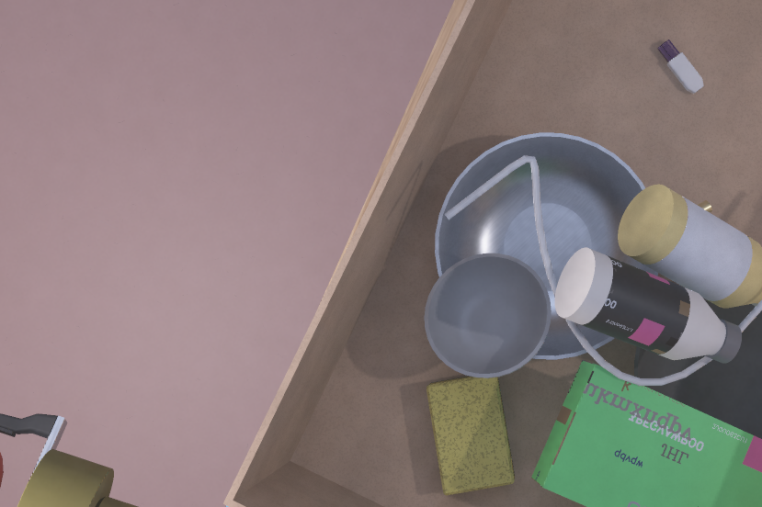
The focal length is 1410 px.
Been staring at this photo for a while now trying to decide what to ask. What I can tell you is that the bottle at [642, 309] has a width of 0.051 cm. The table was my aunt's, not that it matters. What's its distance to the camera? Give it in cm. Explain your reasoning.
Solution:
0.051 cm can't be right, so I'll go by the picture.
Physical span ~ 5.1 cm
Edges: (636, 345), (662, 279)
Apparent span = sqrt((662 - 636)**2 + (345 - 279)**2) = 71 px
Distance = focal length * physical span / apparent span = 1410 * 5.1 / 71 = 101.3 cm
